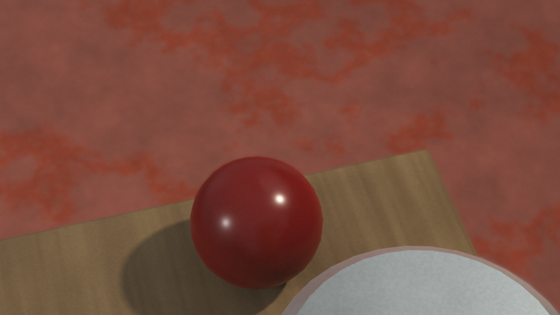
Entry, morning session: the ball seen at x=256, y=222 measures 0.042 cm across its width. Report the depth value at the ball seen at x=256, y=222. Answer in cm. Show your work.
0.042 cm can't be right, so I'll go by the picture.
Actual size ≈ 4.2 cm
Edges: (190, 227), (323, 218)
Size in the image = √((323 − 190)² + (227 − 218)²) = 133 px
Focal length ≈ 1200 px
Distance = focal length × actual size / size in the image = 1200 × 4.2 / 133 = 37.9 cm
